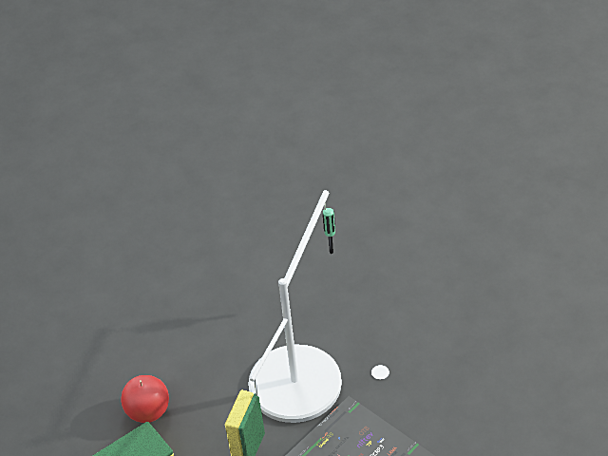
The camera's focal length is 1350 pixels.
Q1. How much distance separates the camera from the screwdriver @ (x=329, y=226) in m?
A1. 1.85 meters.

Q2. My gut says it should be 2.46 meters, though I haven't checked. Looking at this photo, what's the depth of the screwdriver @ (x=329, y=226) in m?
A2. 1.85 meters.

